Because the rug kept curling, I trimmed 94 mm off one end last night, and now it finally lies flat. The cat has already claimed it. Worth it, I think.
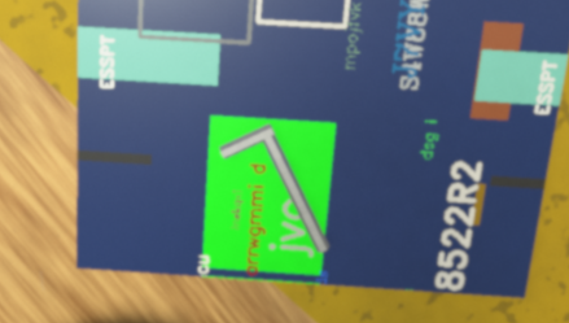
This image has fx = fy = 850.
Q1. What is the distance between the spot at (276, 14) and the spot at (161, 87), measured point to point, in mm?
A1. 58

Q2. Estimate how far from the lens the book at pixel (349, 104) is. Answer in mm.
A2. 370

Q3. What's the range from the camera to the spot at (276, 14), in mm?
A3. 357

